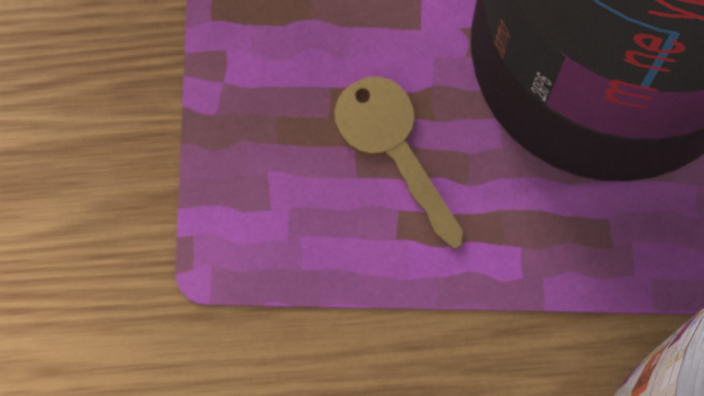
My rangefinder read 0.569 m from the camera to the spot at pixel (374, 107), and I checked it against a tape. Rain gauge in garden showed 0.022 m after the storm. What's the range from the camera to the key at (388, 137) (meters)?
0.567 m

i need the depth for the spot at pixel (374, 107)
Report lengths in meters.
0.569 m

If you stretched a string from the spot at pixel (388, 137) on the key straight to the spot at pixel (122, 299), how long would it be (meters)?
0.099 m

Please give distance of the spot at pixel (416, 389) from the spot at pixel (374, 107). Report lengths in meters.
0.091 m

